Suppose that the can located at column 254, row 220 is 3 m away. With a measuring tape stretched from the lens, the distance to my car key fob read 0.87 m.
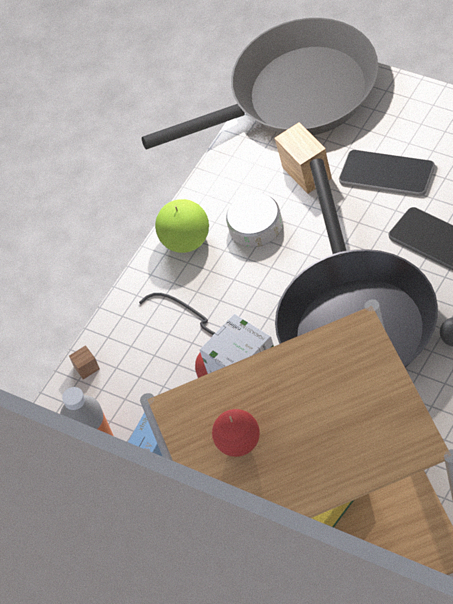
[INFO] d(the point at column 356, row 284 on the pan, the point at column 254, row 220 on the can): 0.19 m.
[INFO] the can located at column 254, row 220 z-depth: 3 m.
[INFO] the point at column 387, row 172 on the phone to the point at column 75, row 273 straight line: 1.18 m.
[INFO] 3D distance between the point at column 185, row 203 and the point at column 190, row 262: 0.09 m.
